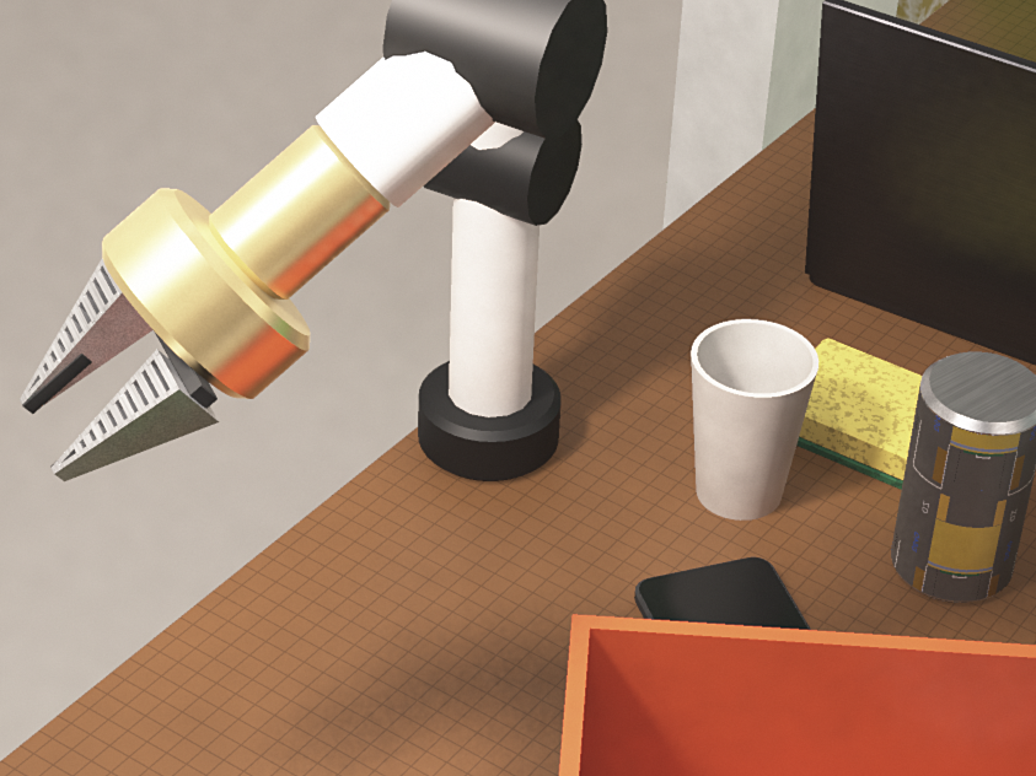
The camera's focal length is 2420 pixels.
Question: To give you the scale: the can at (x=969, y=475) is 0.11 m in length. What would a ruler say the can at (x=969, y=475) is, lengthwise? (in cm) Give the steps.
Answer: Actual span = 11.0 cm (your figure)
So the length is 11.0 cm.
